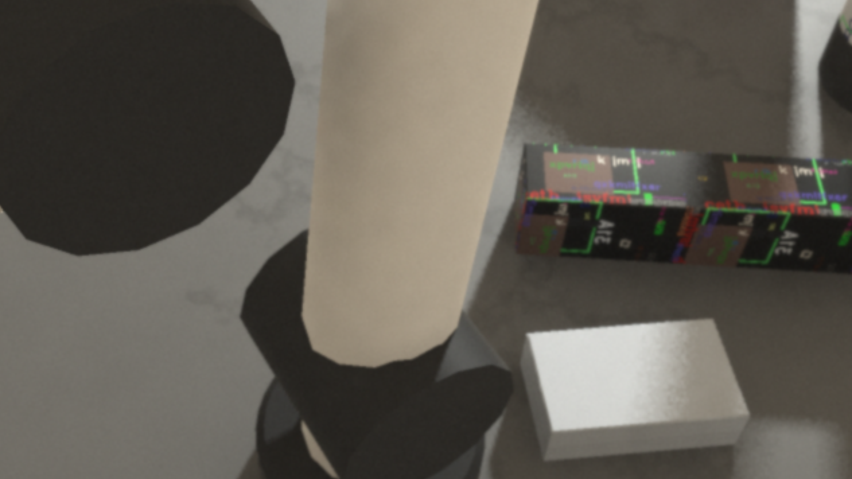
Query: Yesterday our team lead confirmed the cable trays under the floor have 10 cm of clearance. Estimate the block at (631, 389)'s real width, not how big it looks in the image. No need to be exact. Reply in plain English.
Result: For the block at (631, 389), the width is 6 cm.
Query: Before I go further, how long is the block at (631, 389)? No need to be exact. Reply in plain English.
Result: Along its longest axis, the block at (631, 389) measures 9 cm.
